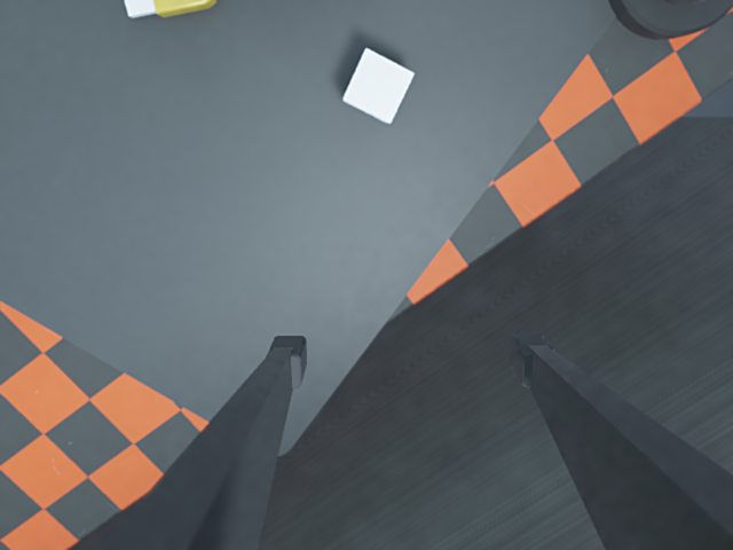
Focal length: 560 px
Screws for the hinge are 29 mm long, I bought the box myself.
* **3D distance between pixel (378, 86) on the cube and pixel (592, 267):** 479 mm
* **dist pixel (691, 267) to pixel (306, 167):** 435 mm
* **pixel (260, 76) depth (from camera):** 385 mm
